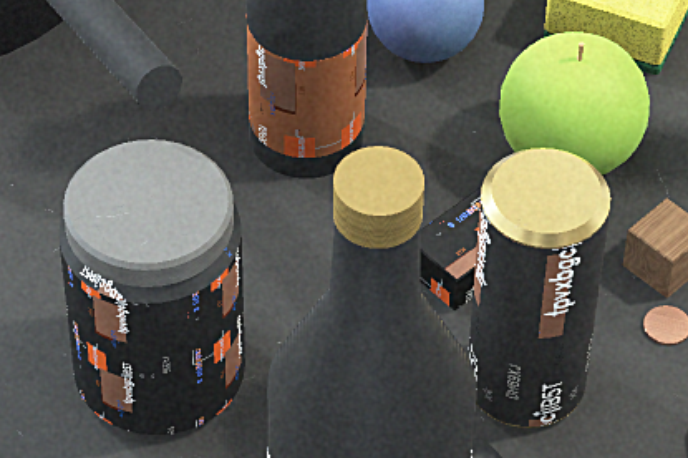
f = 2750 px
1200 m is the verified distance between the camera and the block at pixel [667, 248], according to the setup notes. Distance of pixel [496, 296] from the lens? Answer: 1144 millimeters.
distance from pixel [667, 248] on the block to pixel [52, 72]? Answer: 317 millimeters.
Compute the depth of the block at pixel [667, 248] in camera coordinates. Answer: About 1240 millimeters, going by the photo. Is 1200 m a typo?
